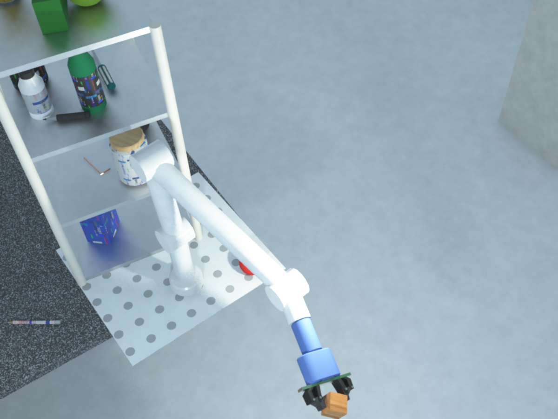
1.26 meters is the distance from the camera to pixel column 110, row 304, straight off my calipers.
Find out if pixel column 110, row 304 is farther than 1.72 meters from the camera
no
